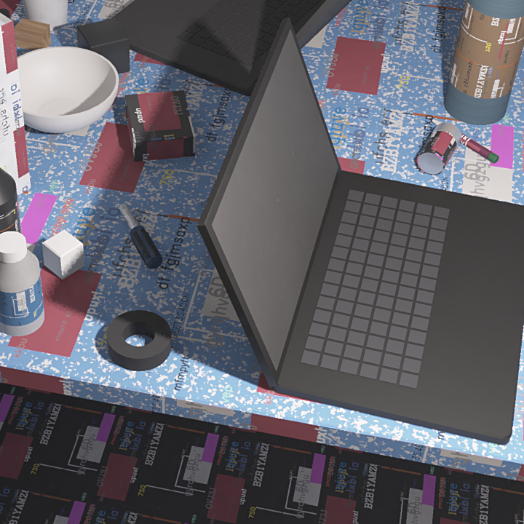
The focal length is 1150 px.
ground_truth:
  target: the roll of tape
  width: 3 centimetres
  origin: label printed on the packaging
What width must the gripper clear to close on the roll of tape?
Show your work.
Actual size: about 3.0 cm (given)
There's nothing to calculate: the width is 3.0 cm.
